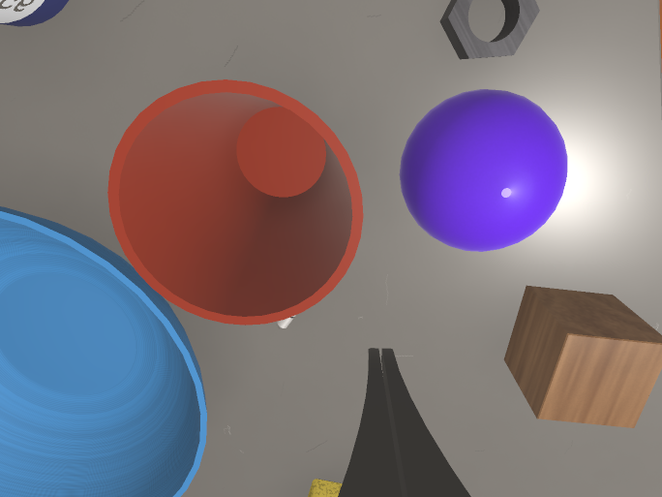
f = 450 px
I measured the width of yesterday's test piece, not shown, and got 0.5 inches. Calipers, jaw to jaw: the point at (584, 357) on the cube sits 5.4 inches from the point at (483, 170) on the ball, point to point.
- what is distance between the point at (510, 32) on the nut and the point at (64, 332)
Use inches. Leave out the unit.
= 13.6
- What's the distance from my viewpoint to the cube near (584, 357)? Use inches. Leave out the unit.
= 10
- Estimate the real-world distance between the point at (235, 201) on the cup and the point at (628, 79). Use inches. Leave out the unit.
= 9.3
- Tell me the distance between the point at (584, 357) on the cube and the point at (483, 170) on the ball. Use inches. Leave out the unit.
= 5.4
